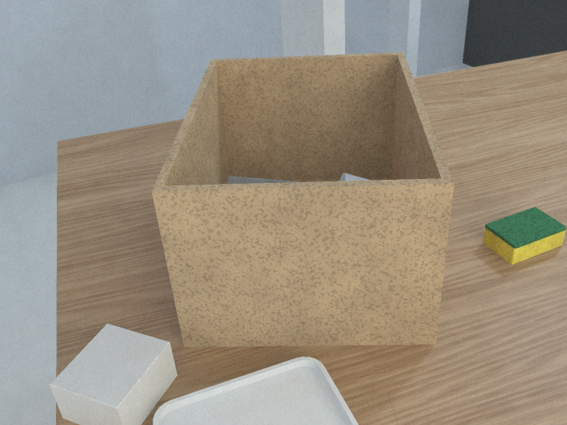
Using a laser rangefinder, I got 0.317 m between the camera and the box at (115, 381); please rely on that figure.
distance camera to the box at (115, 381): 0.317 m
